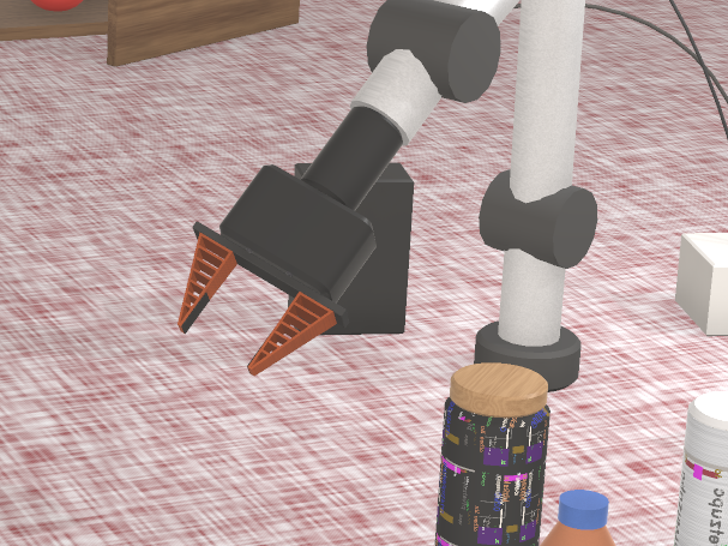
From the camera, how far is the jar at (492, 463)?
1.65 m.
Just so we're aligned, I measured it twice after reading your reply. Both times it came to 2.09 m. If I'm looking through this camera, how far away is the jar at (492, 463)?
2.09 m.
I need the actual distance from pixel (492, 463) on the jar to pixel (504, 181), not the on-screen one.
0.55 m.
